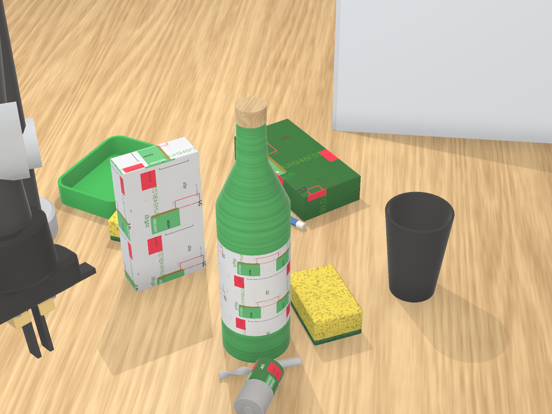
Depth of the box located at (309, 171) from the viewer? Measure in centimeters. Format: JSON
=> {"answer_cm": 127.1}
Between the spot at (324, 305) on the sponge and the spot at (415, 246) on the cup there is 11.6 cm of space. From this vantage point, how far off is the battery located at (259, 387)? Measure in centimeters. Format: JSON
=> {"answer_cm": 94.4}
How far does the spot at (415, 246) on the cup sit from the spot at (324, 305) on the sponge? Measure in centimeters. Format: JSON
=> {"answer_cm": 11.6}
